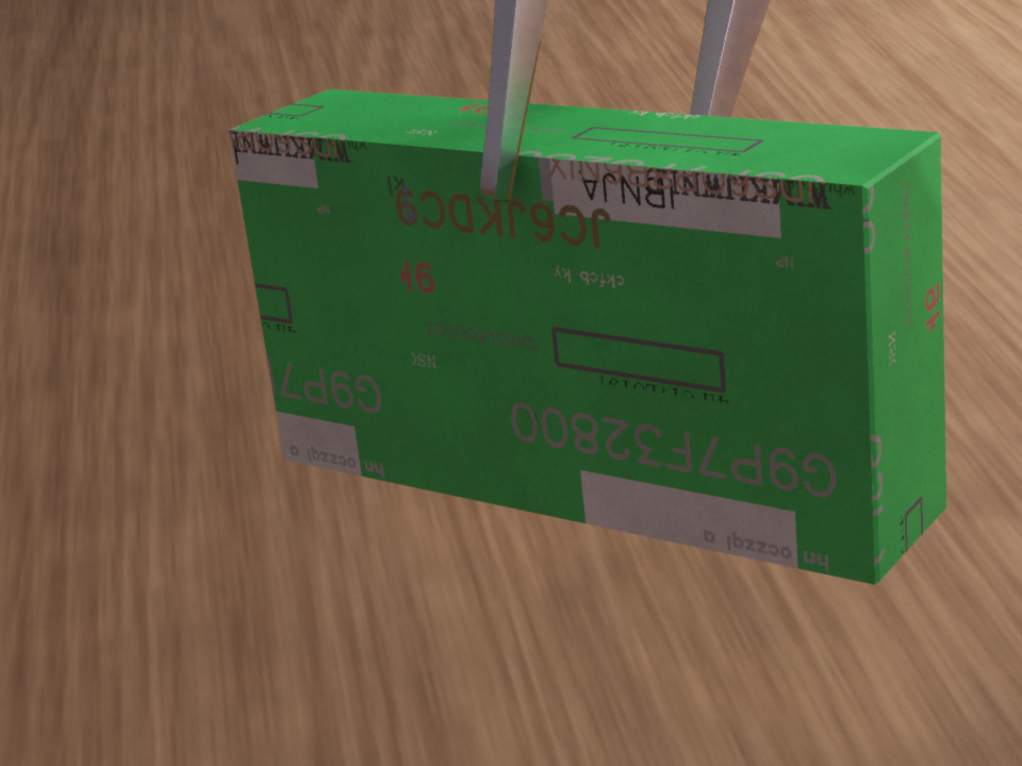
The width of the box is 98 mm.
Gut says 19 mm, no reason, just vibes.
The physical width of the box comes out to 98 mm.
